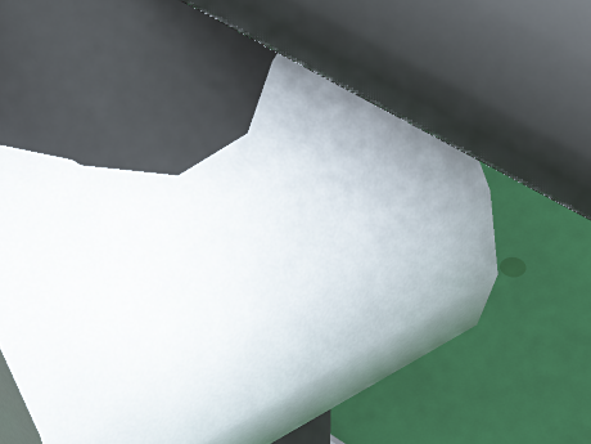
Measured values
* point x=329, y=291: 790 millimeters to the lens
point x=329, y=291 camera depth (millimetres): 790
